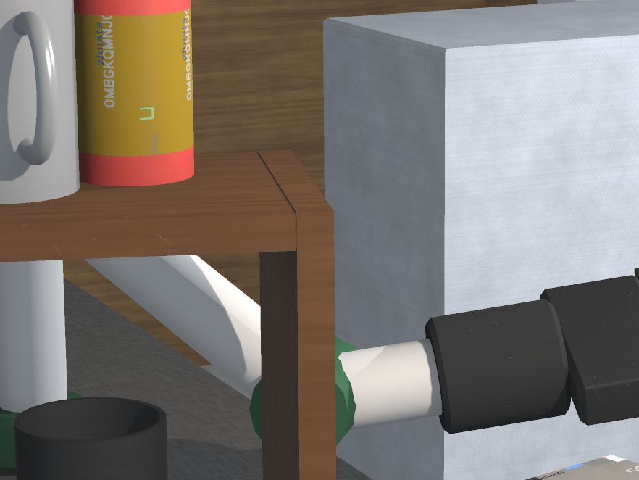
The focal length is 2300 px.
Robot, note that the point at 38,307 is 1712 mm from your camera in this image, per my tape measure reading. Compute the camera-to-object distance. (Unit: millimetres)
1712 mm from the camera.
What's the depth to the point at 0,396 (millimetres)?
The depth is 1740 mm.
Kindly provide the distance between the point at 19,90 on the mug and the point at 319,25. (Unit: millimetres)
Straight line: 4080 mm.
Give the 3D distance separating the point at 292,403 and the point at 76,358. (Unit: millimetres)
Straight line: 721 mm.
